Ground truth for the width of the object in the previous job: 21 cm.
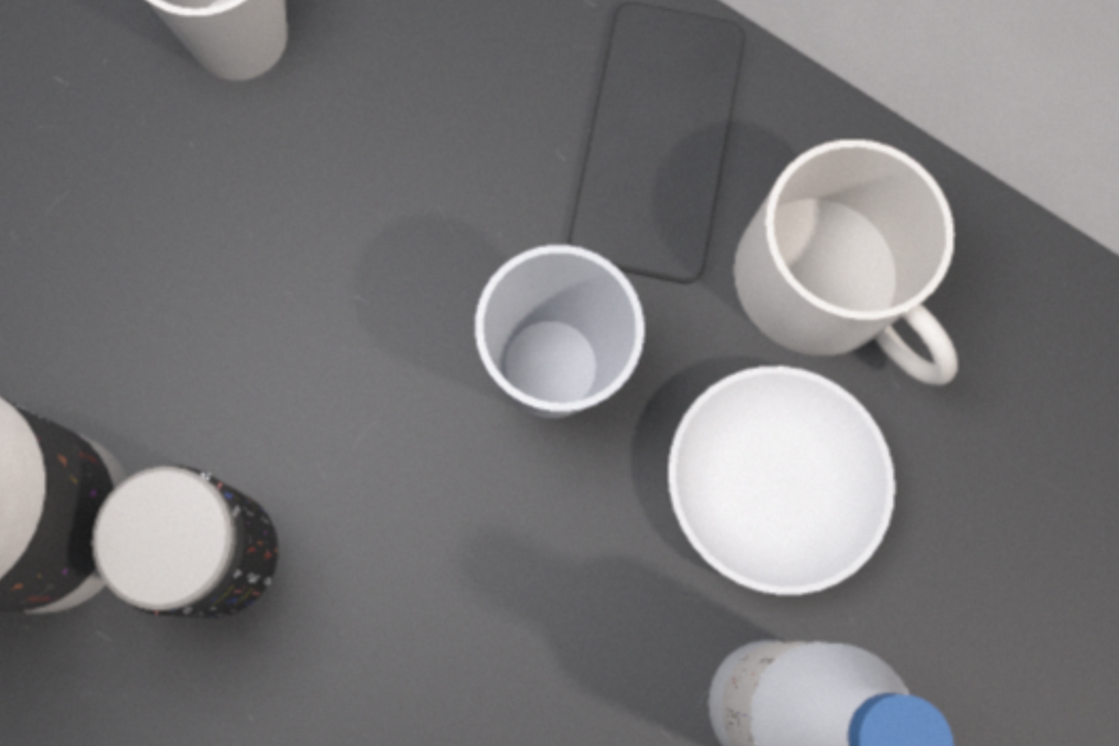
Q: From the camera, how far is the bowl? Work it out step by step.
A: Real size ≈ 10.7 cm
Edge pixels: (699, 398), (861, 561)
Size in pixels = √((861 - 699)² + (561 - 398)²) = 230 px
Focal length ≈ 1440 px
Distance = focal length · real size / size in pixels = 1440 · 10.7 / 230 = 67.0 cm
